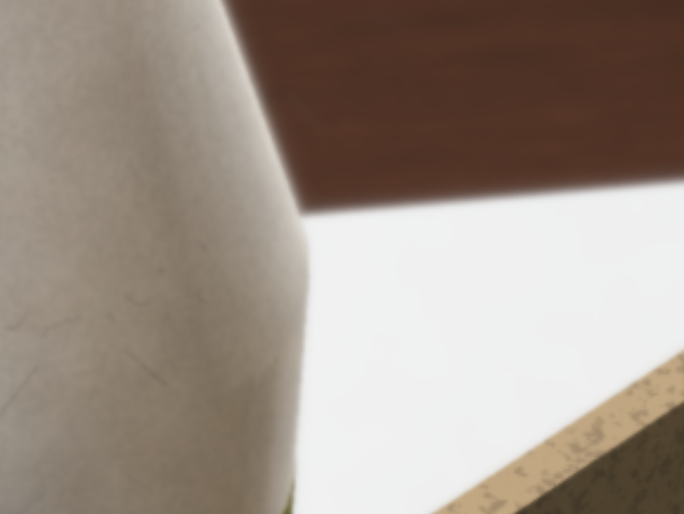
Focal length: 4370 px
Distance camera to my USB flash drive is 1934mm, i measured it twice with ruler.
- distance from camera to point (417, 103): 1759mm
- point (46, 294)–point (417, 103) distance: 1387mm
